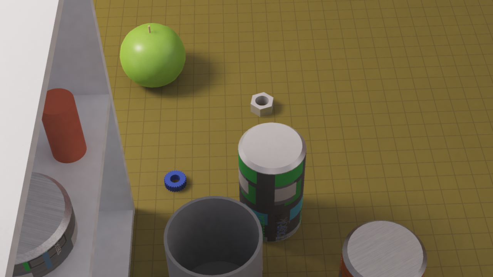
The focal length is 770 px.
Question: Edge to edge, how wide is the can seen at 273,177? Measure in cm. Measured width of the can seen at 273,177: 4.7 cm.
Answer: 4.7cm

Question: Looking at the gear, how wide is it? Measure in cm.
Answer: about 1.8cm

